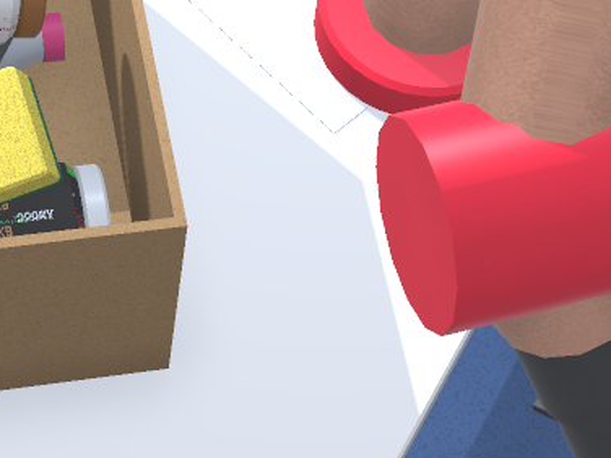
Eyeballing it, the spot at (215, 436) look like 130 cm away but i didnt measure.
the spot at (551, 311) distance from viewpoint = 106.3 cm
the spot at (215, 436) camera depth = 134.7 cm
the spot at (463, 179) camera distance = 100.6 cm
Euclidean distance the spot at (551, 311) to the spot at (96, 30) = 50.1 cm
